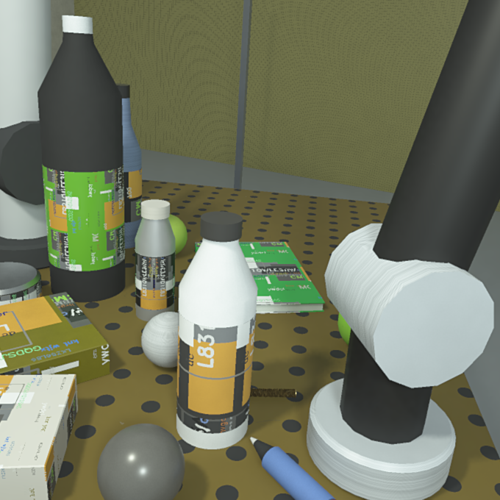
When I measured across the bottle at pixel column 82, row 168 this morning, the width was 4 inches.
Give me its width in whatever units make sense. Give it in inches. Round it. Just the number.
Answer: 4
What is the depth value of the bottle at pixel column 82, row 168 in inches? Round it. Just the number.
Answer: 27
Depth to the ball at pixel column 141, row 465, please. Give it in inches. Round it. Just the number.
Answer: 16
